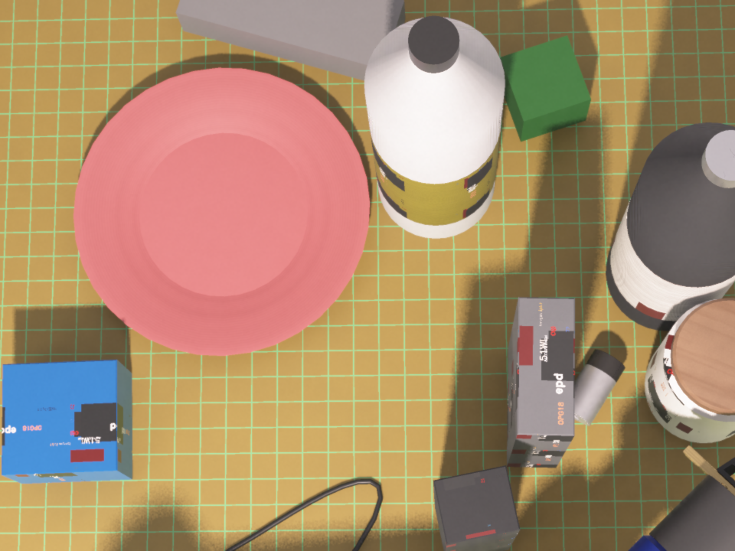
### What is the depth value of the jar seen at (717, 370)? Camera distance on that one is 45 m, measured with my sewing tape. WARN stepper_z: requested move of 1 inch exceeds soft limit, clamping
That 45 m doesn't fit this picture. I'd estimate 45.2 inches.

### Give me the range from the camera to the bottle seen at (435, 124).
Roughly 42.4 inches.

